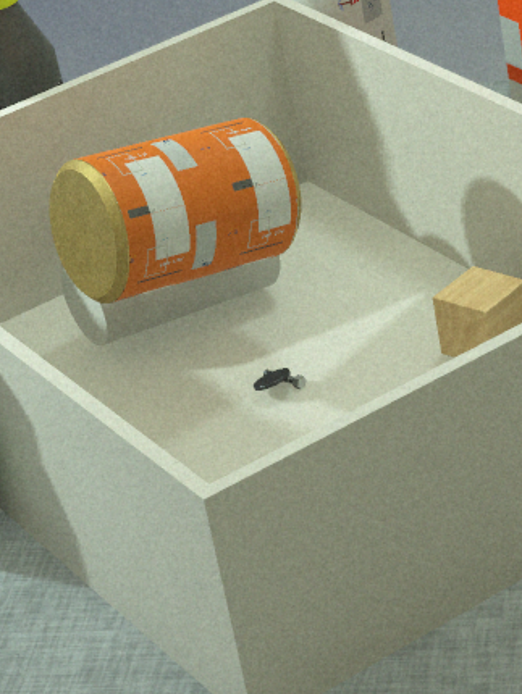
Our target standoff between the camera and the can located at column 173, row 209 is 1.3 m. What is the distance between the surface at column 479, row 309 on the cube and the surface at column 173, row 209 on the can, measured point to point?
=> 0.161 m
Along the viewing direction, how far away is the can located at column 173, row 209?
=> 1.259 m
